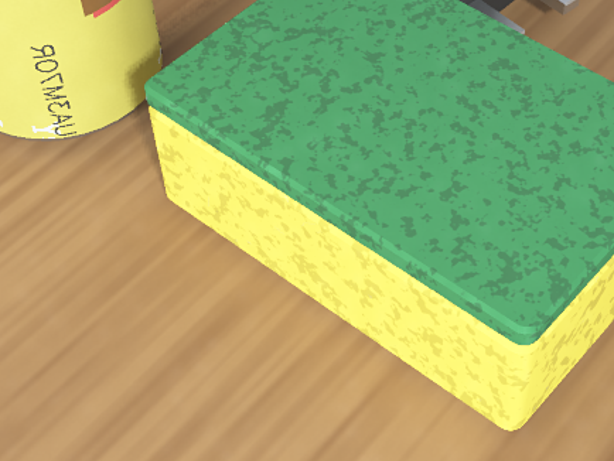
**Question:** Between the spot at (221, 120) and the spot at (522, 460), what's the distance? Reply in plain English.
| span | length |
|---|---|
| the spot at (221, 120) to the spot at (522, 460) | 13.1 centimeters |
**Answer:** The spot at (221, 120) and the spot at (522, 460) are 13.1 centimeters apart.

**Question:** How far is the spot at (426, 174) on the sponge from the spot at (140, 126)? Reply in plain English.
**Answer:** From the spot at (426, 174) on the sponge to the spot at (140, 126) it is 13.1 centimeters.

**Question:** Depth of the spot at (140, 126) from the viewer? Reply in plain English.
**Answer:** The range from the camera to the spot at (140, 126) is 43.5 centimeters.

